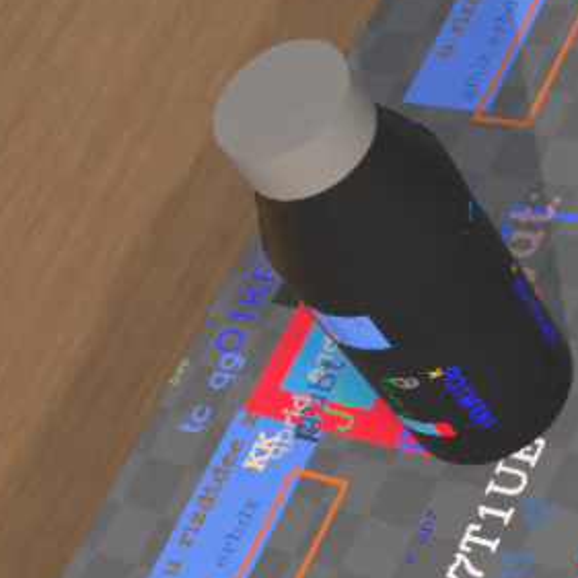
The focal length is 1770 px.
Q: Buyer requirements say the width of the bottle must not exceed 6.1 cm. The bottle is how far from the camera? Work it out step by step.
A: Real size ≈ 4.3 cm
Edges: (307, 307), (475, 195)
Size in pixels = √((475 - 307)² + (307 - 195)²) = 202 px
Distance = focal length × real size / size in pixels = 1770 × 4.3 / 202 = 37.7 cm
